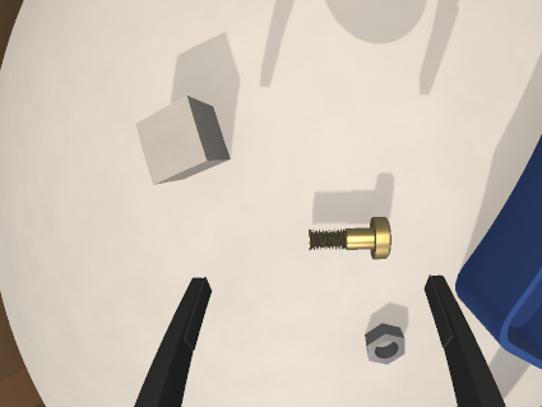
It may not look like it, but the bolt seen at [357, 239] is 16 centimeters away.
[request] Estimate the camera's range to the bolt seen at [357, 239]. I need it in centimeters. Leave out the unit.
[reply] 16
